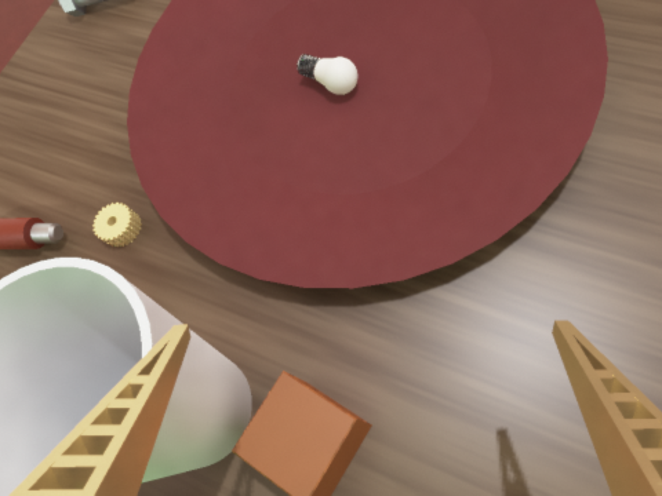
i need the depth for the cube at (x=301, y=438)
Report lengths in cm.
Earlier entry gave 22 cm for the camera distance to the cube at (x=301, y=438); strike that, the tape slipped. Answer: approx. 20.5 cm
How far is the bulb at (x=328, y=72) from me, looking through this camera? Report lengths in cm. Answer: approx. 28.6 cm
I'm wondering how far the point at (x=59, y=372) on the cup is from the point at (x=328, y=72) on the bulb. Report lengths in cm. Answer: approx. 18.9 cm
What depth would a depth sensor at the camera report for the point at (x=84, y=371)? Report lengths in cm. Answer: approx. 22.1 cm
